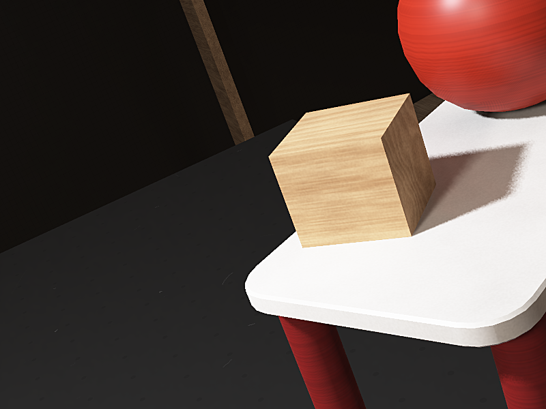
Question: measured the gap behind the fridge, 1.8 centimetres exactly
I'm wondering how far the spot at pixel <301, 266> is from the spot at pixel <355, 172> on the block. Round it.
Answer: 4 centimetres

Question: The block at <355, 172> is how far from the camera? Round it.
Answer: 27 centimetres

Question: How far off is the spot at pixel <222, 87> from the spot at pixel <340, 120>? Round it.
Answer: 255 centimetres

